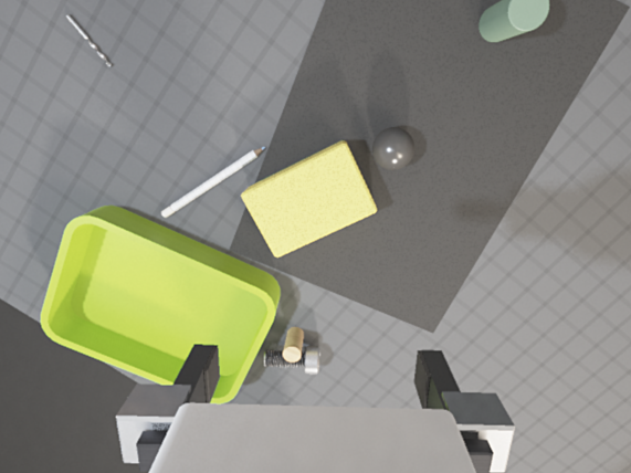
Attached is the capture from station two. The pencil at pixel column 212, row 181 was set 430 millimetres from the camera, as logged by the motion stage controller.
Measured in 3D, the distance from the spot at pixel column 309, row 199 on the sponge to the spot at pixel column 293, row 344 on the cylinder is 163 millimetres.
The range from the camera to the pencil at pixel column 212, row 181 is 430 millimetres.
